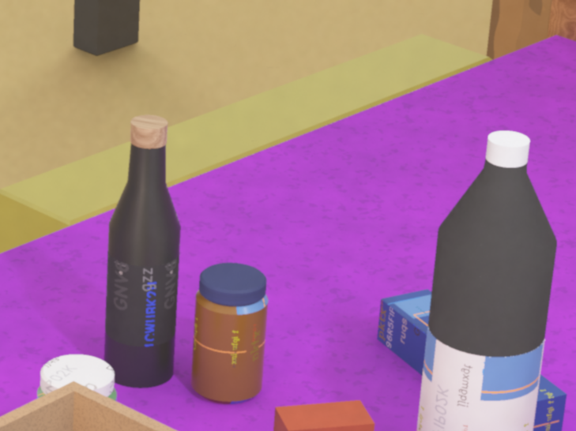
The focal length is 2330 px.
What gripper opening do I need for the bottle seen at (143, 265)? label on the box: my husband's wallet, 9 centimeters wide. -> Looks like 6 centimeters.
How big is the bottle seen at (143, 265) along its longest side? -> About 24 centimeters.
